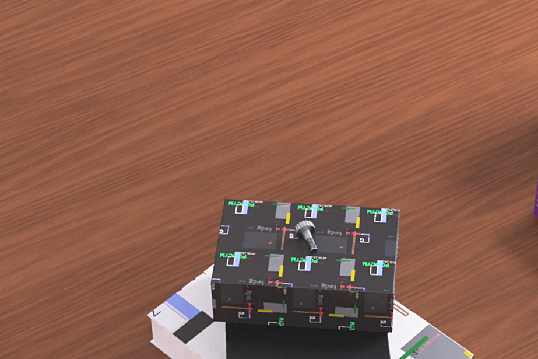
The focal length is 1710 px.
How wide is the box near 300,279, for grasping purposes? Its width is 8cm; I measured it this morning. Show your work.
True span = 8.0 cm (as stated)
So the width is 8.0 cm.
